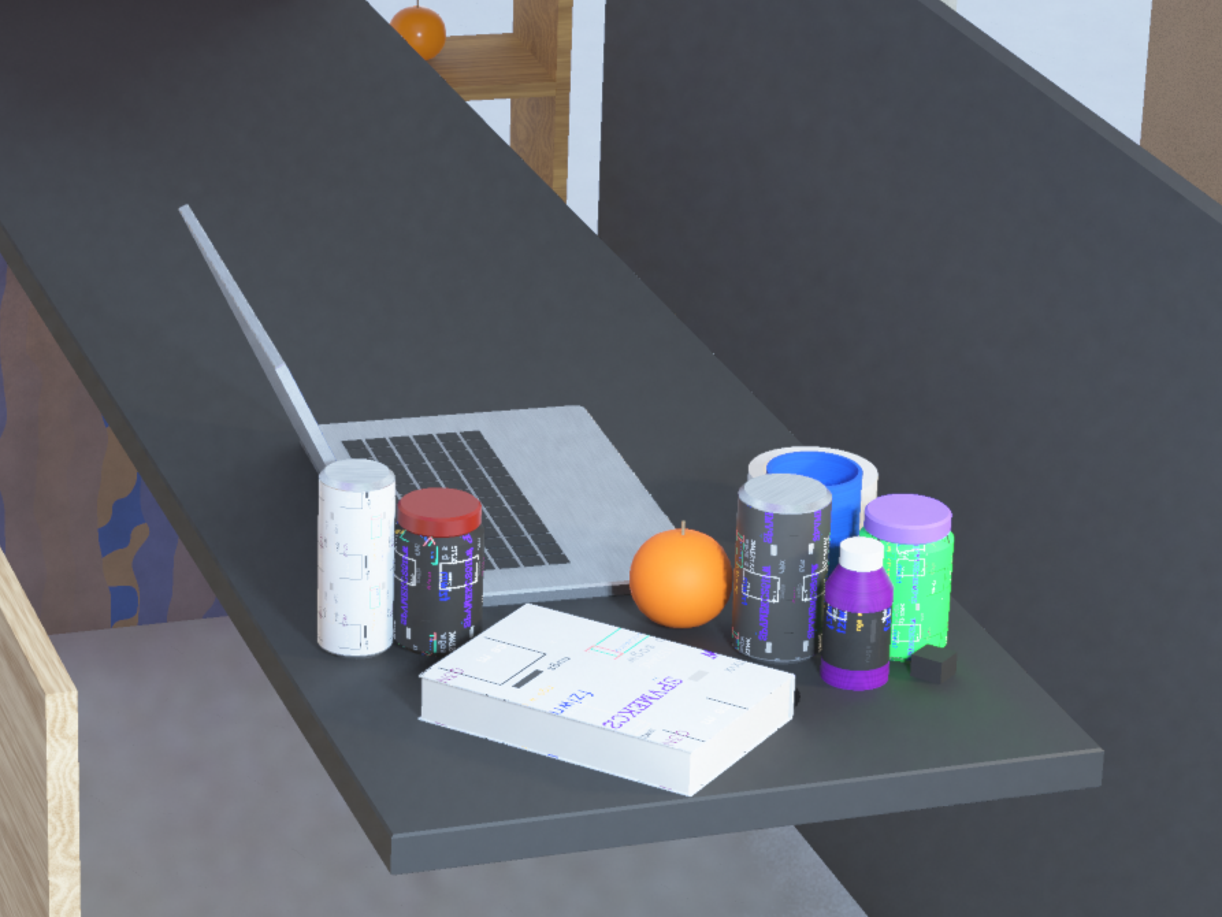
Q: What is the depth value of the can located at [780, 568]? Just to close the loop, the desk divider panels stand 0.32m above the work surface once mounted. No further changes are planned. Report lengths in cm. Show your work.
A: True span ≈ 13.4 cm
Endpoints: (776, 663), (786, 473)
Apparent span = √((786 - 776)² + (663 - 473)²) = 190 px
Focal length ≈ 4560 px
Depth = focal length · true span / apparent span = 4560 · 13.4 / 190 = 321.6 cm
